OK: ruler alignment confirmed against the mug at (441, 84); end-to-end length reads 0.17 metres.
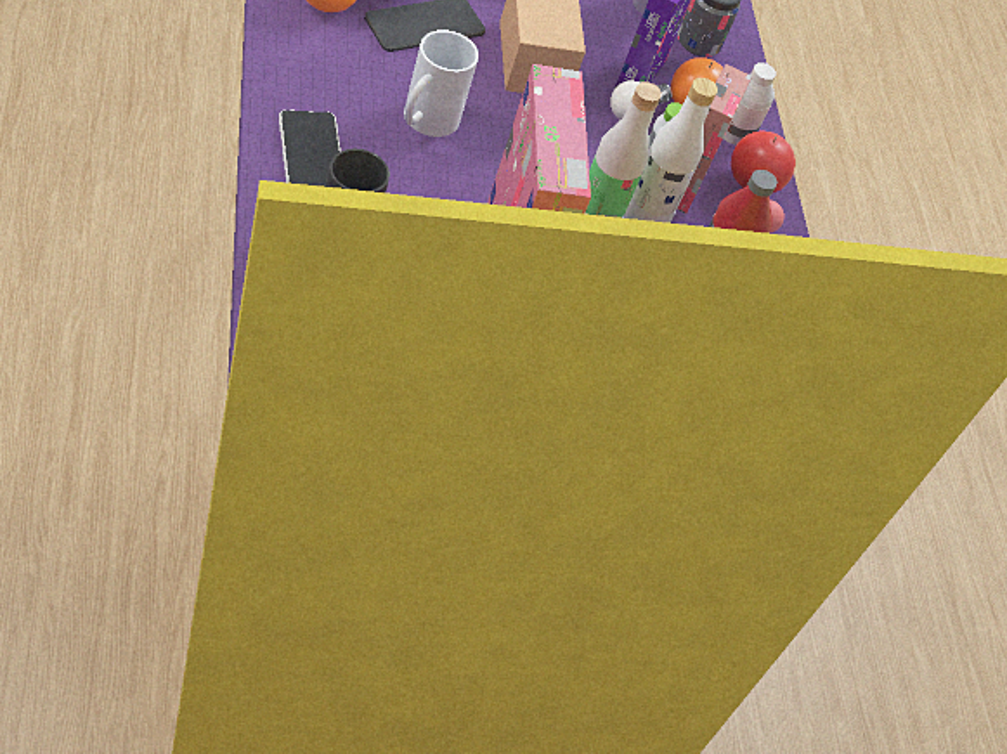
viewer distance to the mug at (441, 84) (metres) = 2.49
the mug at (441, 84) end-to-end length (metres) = 0.17
